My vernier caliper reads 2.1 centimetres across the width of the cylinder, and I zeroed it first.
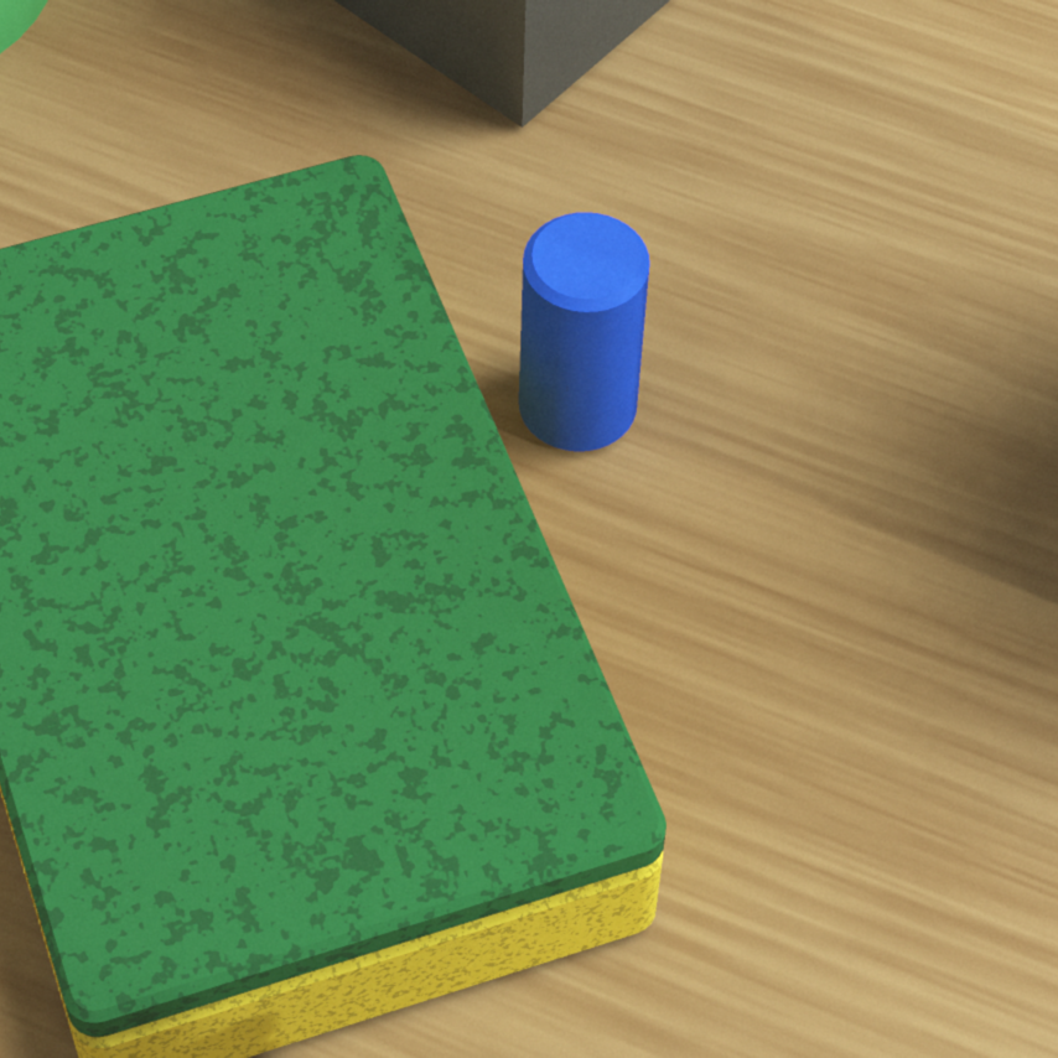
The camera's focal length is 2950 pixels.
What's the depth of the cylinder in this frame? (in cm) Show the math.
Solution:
Actual size ≈ 2.1 cm (given)
Edge pixels: (521, 328), (642, 334)
Size in pixels = √((642 - 521)² + (334 - 328)²) = 121 px
Depth = focal length × actual size / size in pixels = 2950 × 2.1 / 121 = 51.2 cm
